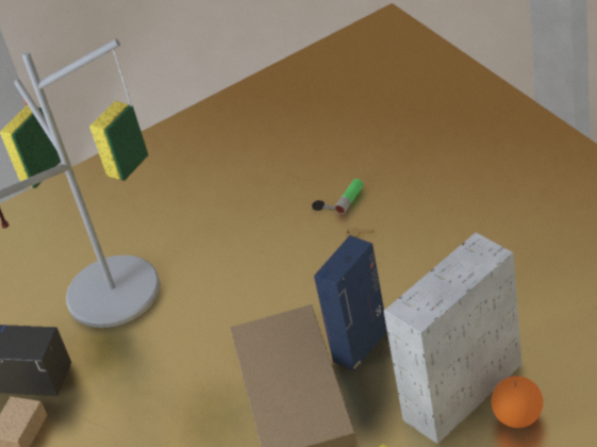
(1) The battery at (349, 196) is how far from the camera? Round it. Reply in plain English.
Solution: In camera coordinates, the battery at (349, 196) has a depth of 2.1 metres.
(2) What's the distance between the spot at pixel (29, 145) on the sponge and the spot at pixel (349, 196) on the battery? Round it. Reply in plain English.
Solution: The vector from the spot at pixel (29, 145) on the sponge to the spot at pixel (349, 196) on the battery has a length of 0.5 metres.
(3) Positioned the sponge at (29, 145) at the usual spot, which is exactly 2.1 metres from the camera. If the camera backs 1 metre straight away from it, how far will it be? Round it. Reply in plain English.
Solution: It works out to 3.1 metres.
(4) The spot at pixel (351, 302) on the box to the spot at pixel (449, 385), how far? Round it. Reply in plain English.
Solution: Going straight from the spot at pixel (351, 302) on the box to the spot at pixel (449, 385) covers 0.2 metres.
